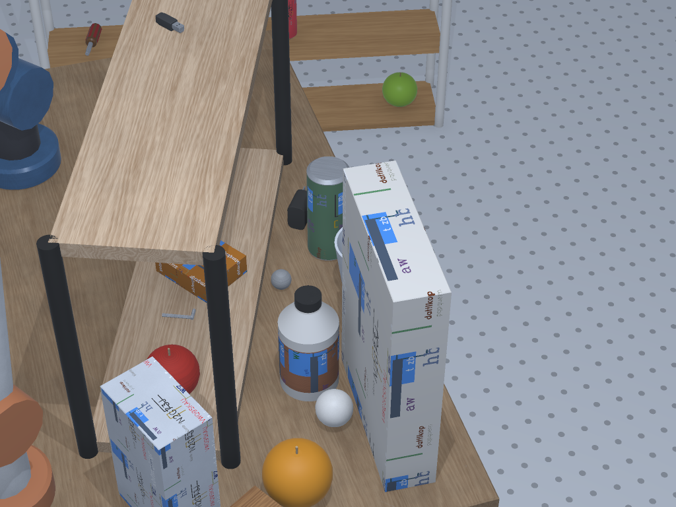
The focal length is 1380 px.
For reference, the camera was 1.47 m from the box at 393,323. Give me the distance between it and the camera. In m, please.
1.47 m
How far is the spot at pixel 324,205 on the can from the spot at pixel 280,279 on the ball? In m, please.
0.12 m
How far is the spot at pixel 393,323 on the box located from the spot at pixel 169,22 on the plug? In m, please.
0.54 m
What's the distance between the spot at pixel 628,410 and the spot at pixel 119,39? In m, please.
1.54 m
